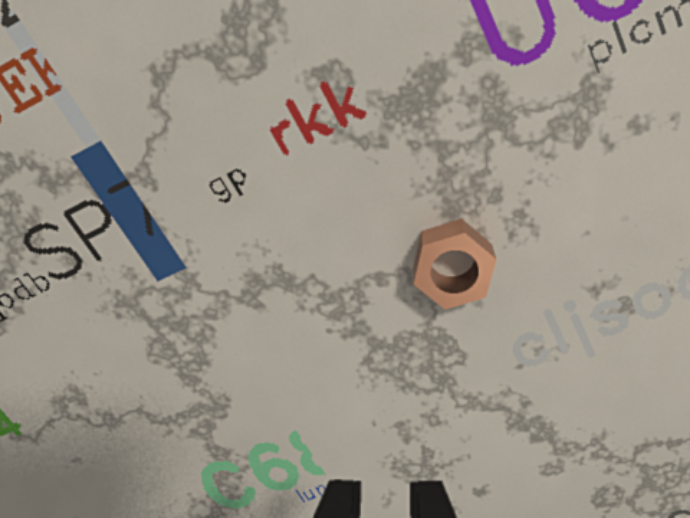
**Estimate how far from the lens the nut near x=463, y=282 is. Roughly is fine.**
0.19 metres.

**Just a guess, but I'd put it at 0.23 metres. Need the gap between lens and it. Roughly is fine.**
0.19 metres.

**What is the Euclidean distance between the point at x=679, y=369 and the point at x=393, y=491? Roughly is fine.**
0.09 metres.

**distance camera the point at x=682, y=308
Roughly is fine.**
0.19 metres.

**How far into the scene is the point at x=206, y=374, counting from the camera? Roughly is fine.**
0.21 metres.

